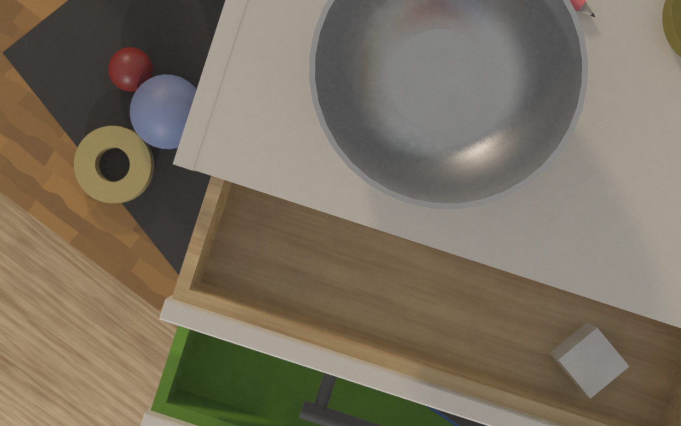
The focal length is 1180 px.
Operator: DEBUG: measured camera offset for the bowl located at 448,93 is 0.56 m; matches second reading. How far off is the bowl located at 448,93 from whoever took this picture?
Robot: 0.56 m
